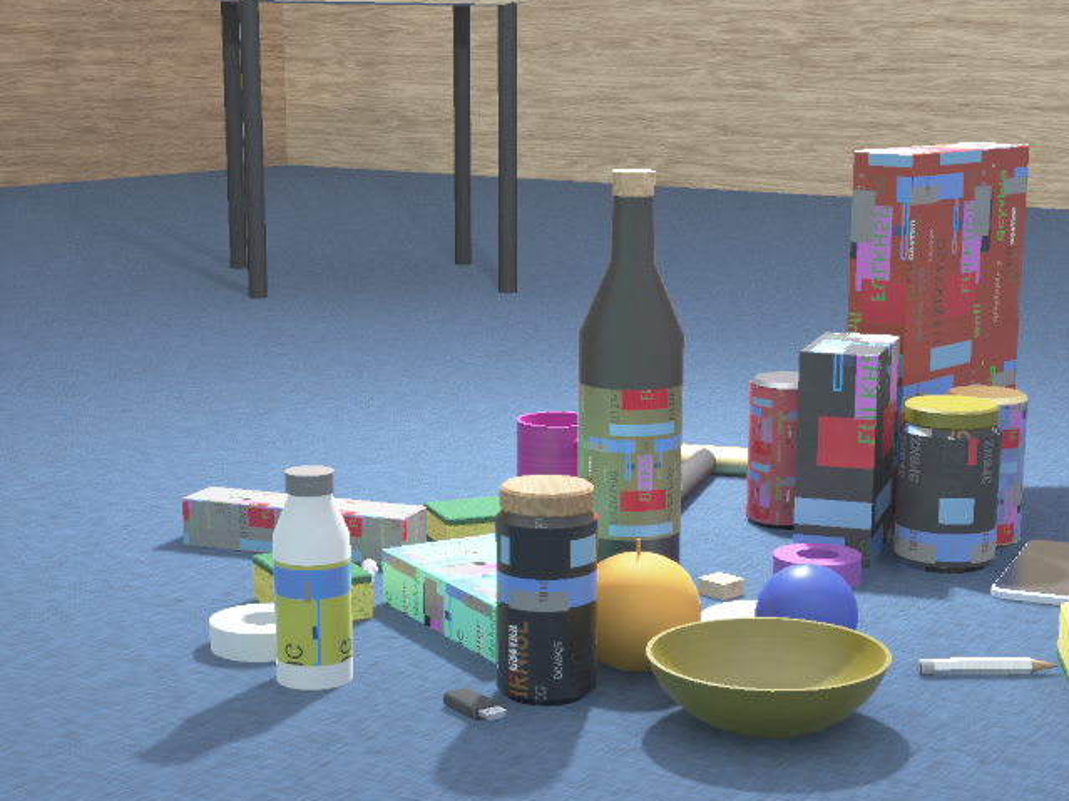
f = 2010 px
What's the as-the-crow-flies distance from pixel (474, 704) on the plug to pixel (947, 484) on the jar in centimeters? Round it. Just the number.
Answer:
47
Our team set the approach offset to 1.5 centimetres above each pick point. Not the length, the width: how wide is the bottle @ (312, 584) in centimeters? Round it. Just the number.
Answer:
5
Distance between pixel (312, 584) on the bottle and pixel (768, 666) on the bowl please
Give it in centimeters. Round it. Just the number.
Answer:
29
